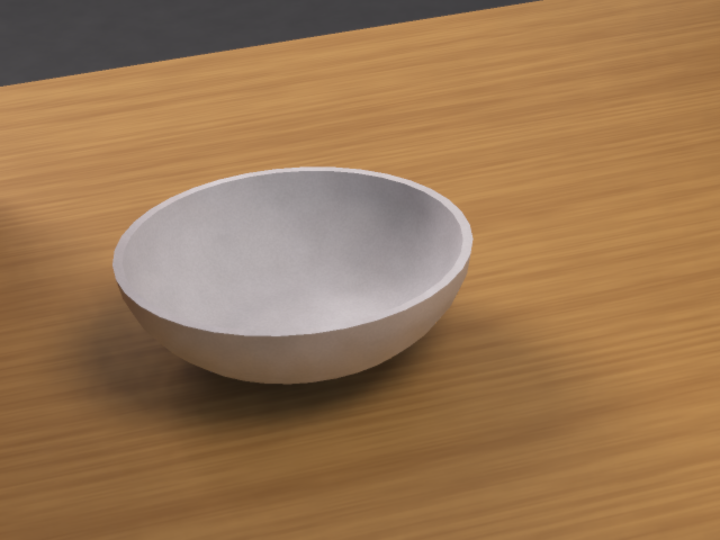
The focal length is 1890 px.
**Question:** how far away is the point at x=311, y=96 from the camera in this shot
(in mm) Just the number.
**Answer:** 769

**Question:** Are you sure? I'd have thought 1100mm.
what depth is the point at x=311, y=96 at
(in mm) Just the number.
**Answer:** 769

